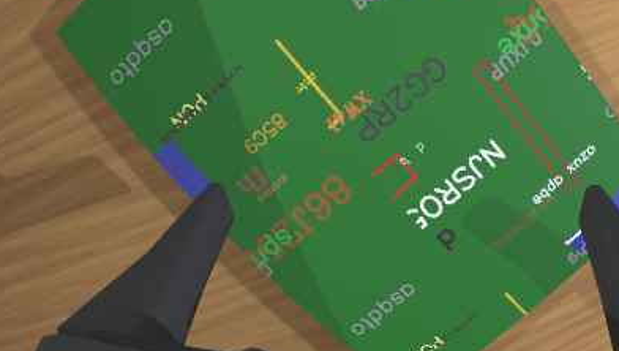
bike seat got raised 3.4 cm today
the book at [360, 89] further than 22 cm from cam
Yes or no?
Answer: no
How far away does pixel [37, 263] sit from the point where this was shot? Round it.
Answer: 21 cm
